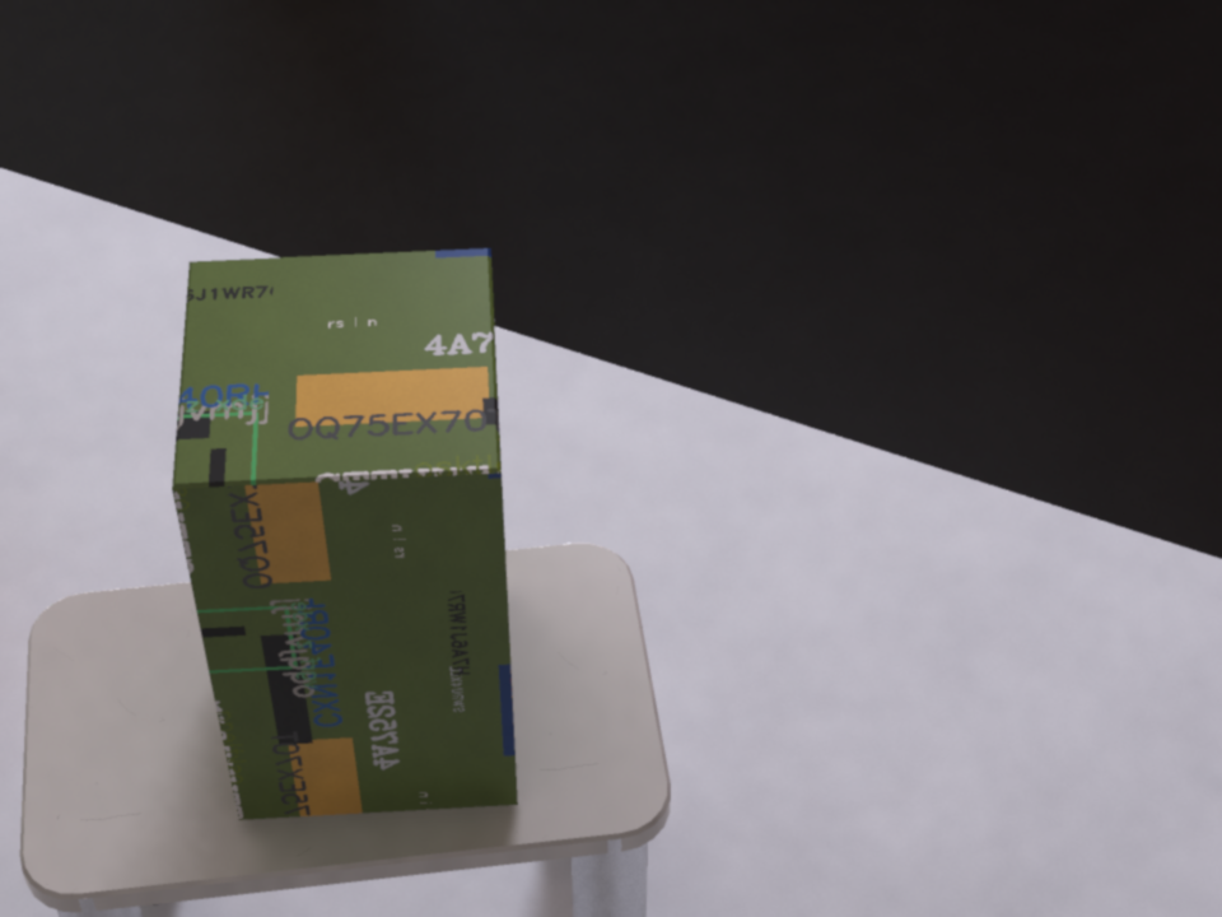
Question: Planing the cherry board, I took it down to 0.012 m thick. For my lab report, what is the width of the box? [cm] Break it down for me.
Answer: Depth: about 52.5 cm
Endpoints: (182, 542), (503, 526)
Size in pixels = sqrt((503 - 182)^2 + (542 - 526)^2) = 321 px
Focal length: about 2400 px
Real size = depth * size in pixels / focal length = 52.5 * 321 / 2400 = 7.0 cm
